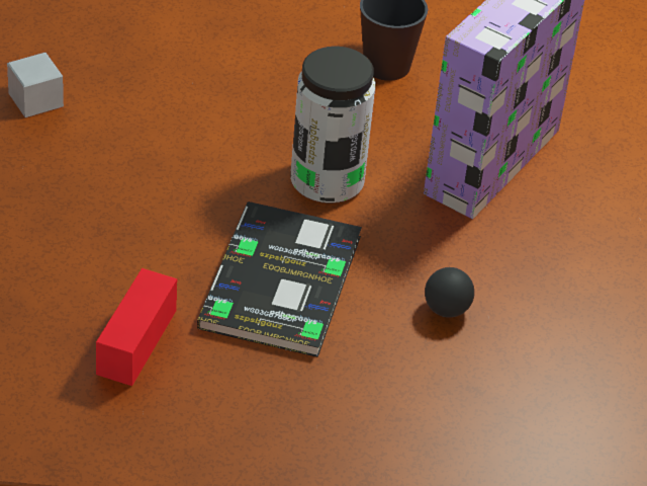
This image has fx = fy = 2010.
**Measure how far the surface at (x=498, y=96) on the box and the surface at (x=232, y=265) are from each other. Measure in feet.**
about 1 foot

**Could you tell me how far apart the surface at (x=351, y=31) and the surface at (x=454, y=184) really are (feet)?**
about 1 foot

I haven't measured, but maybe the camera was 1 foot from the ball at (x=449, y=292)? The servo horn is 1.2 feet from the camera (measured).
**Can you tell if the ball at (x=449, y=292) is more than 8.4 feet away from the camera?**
no

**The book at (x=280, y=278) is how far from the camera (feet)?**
about 6.4 feet

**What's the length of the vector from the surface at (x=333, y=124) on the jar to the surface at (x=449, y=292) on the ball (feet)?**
about 0.7 feet

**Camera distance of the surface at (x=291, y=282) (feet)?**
about 6.4 feet

